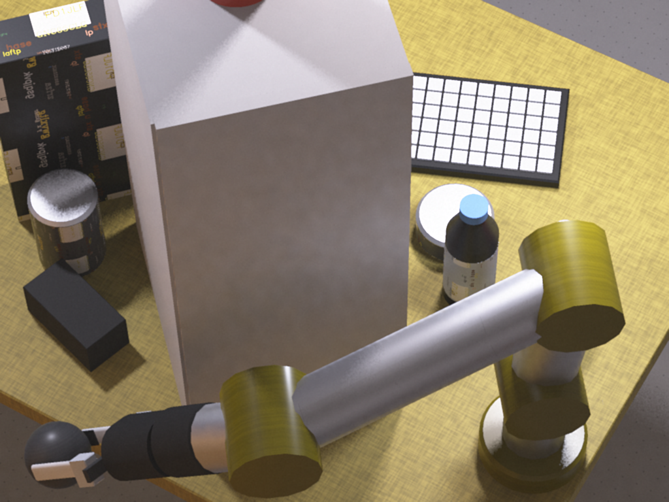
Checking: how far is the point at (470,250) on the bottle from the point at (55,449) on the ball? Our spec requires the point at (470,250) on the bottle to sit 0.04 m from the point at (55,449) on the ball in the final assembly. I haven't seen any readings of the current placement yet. I'd say 0.47 m.
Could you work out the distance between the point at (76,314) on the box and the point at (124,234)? Estimated: 0.15 m.
